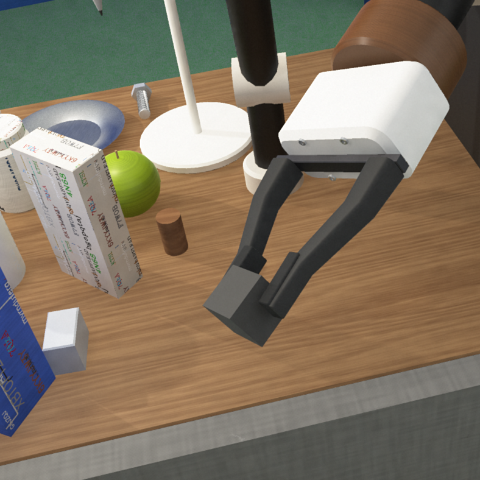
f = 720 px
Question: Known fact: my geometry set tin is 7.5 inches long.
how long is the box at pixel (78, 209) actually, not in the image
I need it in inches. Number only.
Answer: 7.1

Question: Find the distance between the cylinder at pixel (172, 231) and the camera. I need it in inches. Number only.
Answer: 29.9

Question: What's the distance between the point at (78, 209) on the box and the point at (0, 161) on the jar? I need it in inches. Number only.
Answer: 7.8

